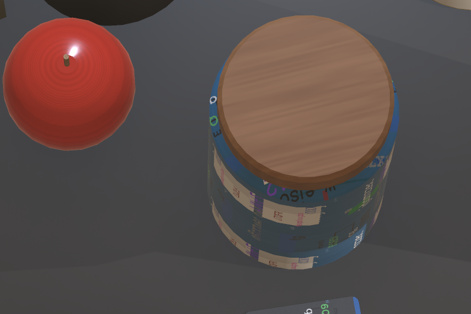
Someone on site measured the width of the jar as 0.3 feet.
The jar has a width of 0.3 feet.
